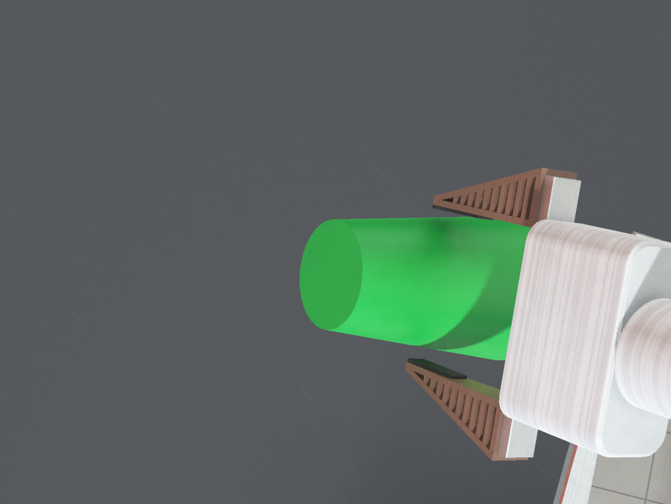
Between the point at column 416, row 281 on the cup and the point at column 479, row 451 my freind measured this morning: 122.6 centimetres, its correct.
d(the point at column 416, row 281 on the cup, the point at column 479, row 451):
122.6 centimetres
